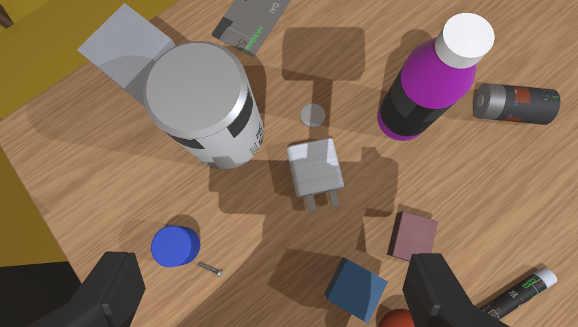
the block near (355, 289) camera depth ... 27.4 centimetres.
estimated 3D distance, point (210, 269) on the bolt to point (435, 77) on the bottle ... 24.3 centimetres.
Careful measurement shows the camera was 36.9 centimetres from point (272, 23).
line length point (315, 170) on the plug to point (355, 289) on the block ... 10.7 centimetres.
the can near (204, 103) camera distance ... 23.4 centimetres.
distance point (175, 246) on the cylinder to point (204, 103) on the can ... 13.2 centimetres.
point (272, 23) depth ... 36.9 centimetres.
